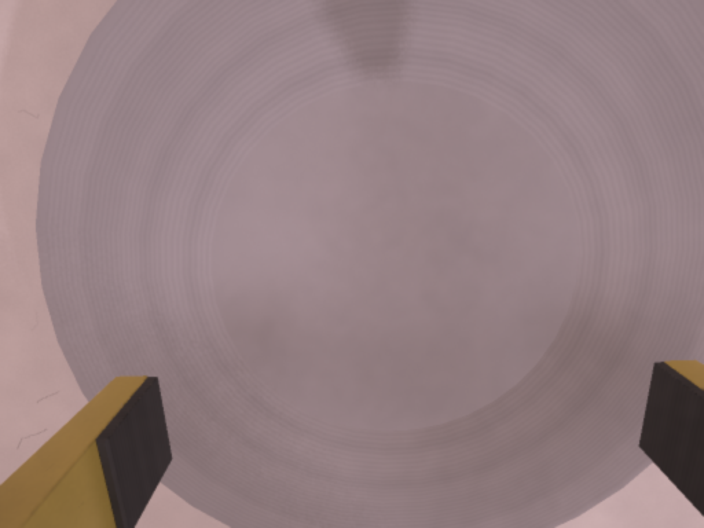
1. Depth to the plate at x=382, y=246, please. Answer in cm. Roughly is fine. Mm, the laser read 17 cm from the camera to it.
17 cm
